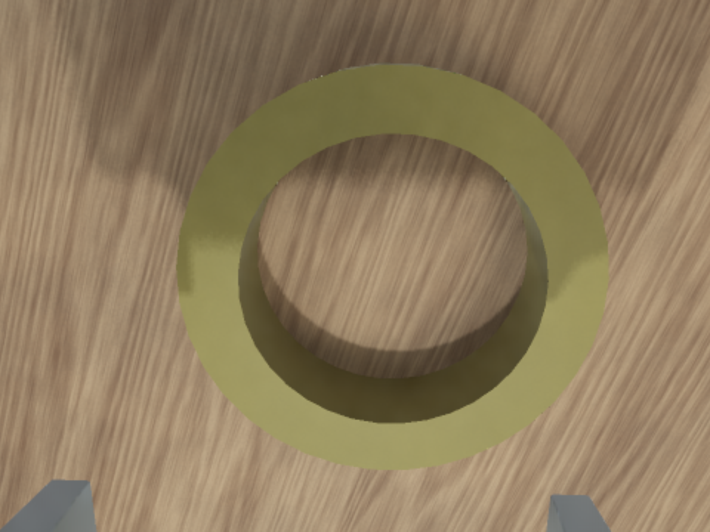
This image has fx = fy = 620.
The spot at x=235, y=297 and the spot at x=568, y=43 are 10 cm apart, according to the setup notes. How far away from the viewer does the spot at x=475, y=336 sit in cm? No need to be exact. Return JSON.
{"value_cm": 17}

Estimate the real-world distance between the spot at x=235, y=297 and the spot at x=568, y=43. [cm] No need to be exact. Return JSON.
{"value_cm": 10}

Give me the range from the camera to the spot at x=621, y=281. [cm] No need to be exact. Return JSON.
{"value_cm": 16}

